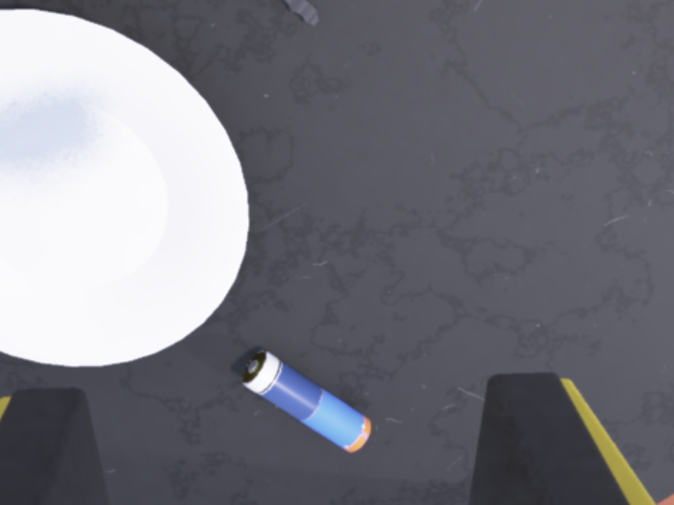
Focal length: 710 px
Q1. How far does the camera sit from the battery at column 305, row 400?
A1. 32 cm

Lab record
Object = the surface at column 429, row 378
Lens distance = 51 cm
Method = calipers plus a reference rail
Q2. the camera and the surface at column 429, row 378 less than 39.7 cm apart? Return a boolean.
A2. False

